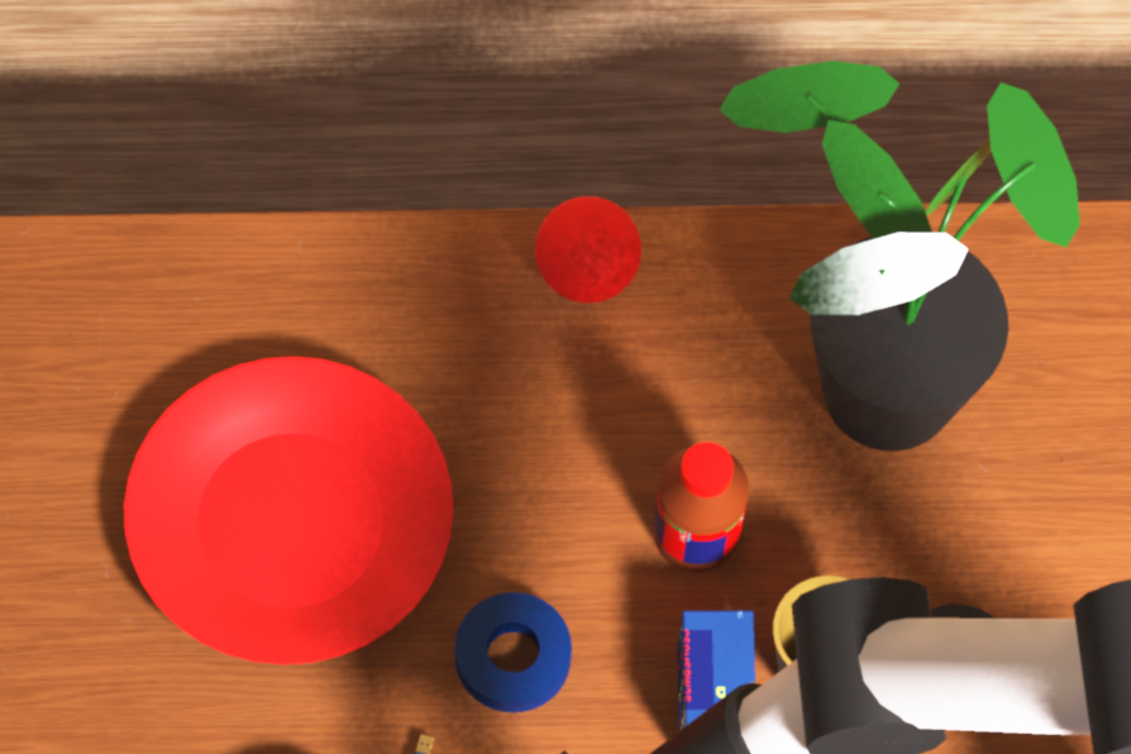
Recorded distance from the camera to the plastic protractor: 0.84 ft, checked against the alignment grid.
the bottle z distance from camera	6.5 ft
